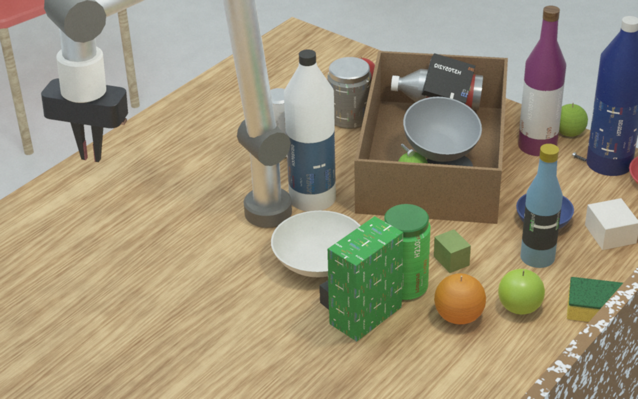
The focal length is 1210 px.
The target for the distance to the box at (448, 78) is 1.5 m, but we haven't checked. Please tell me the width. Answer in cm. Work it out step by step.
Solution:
Distance ≈ 237.6 cm
Endpoints: (426, 73), (470, 85)
Apparent span = sqrt((470 - 426)^2 + (85 - 73)^2) = 46 px
Real span = distance * apparent span / focal length = 237.6 * 46 / 1210 = 9.0 cm
